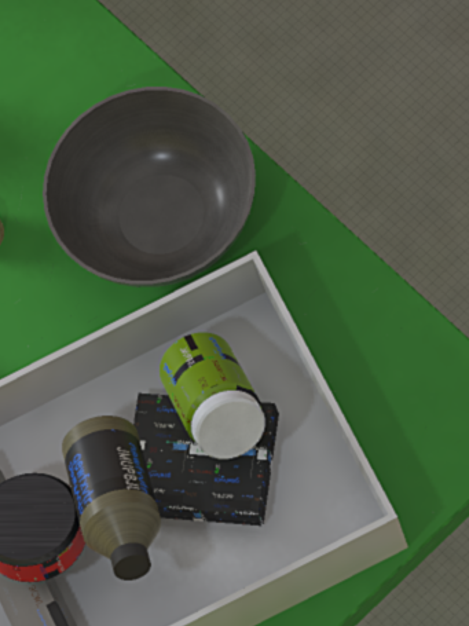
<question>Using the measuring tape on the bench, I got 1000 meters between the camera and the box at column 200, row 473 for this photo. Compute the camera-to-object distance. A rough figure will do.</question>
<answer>That 1000 meters doesn't fit this picture. I'd estimate 3.3 meters.</answer>
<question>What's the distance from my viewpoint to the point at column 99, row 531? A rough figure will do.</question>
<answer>Around 3.1 meters.</answer>
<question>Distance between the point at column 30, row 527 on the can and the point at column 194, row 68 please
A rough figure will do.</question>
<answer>Just about 1.1 meters.</answer>
